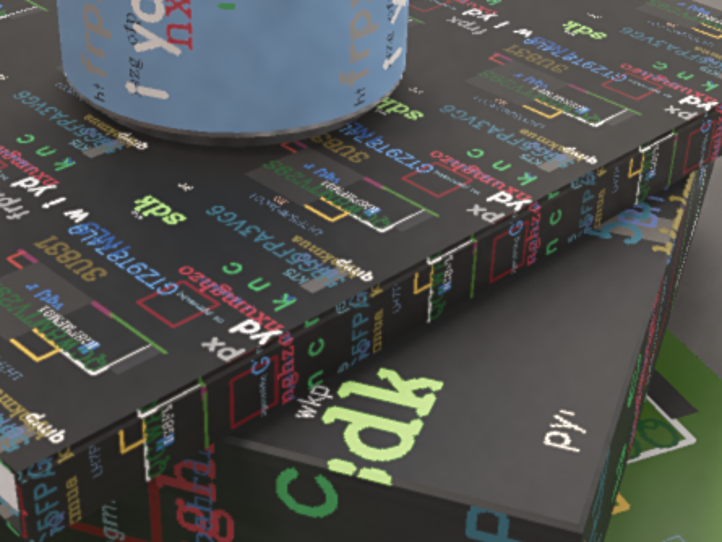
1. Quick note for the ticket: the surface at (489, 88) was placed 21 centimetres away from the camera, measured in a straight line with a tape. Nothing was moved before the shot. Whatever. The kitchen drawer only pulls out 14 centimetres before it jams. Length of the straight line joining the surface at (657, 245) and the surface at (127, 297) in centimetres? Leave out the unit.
7.3
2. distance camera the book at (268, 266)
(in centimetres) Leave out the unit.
16.8
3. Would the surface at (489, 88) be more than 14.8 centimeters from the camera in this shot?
Yes
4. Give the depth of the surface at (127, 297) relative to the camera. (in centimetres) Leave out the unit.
16.1
